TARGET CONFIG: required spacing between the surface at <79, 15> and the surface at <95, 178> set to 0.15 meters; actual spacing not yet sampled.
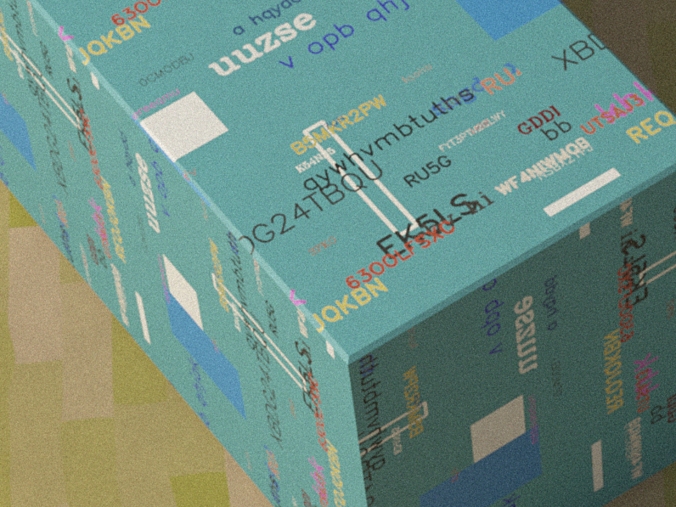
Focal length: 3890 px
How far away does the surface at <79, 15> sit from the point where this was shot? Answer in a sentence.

Relative to the camera, the surface at <79, 15> sits at a depth of 0.651 meters.

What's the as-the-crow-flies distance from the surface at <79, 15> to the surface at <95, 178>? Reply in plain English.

Straight-line distance, the surface at <79, 15> to the surface at <95, 178>: 0.036 meters.

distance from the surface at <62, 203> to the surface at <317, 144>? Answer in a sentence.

The direct distance between the surface at <62, 203> and the surface at <317, 144> works out to 0.088 meters.

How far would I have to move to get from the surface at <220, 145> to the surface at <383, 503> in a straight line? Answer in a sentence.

The vector from the surface at <220, 145> to the surface at <383, 503> has a length of 0.064 meters.

